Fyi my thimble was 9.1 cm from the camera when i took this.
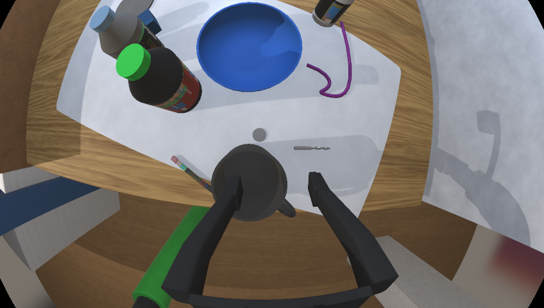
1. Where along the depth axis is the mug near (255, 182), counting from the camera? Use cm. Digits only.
27.1
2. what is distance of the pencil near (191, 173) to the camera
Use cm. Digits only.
25.4
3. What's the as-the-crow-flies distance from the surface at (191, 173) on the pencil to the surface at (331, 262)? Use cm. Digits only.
156.2
